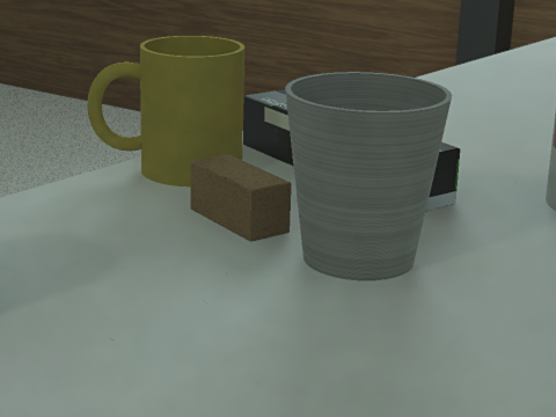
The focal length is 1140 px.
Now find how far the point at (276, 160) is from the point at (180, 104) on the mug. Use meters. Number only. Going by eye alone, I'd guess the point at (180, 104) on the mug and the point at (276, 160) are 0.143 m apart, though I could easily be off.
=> 0.109
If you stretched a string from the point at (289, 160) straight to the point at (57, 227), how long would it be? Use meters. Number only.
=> 0.201
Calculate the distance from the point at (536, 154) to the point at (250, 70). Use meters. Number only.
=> 3.137
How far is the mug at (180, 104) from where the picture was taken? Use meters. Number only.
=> 0.758
